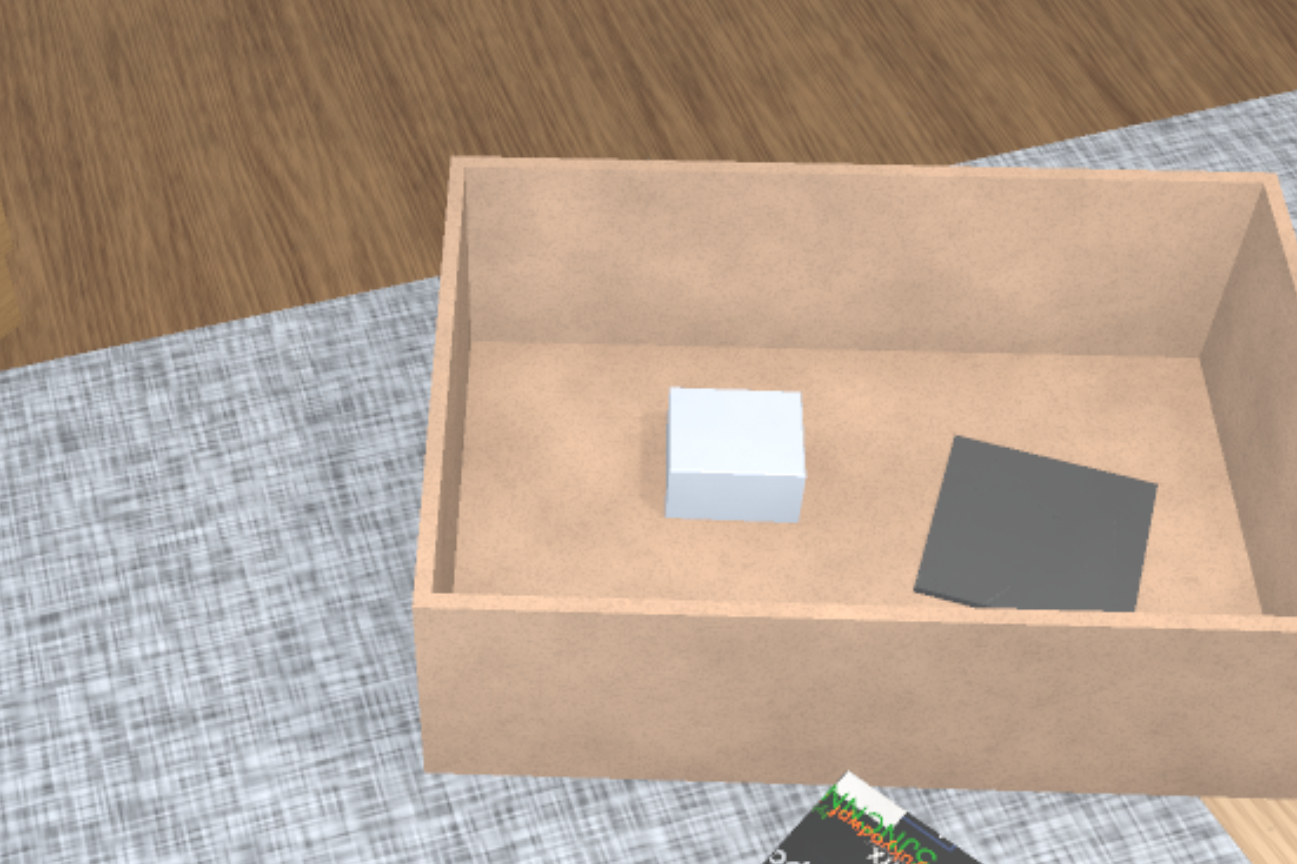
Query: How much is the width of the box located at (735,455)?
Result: It measures about 63 millimetres.
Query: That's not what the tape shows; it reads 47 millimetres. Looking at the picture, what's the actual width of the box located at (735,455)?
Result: 47 millimetres
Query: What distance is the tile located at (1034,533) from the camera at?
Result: 705 millimetres from the camera.
